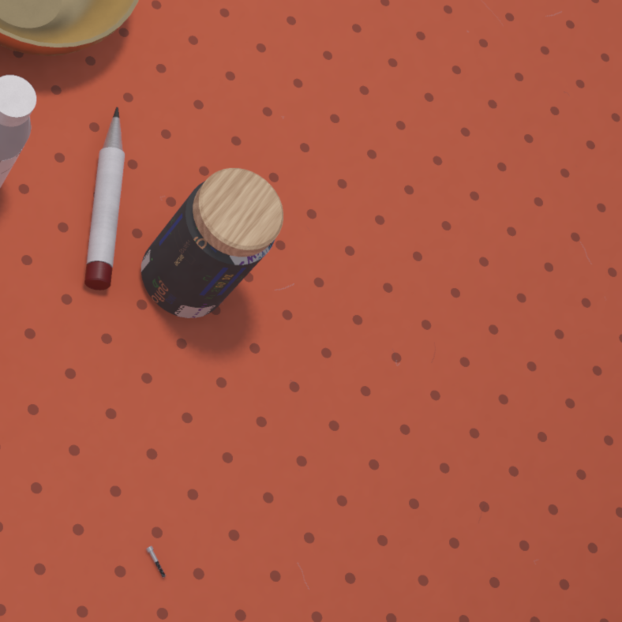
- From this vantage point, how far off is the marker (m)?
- 1.3 meters
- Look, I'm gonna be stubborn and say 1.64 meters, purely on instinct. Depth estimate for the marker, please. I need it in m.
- 1.3 meters
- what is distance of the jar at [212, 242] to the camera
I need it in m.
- 1.21 meters
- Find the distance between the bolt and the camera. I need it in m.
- 1.23 meters
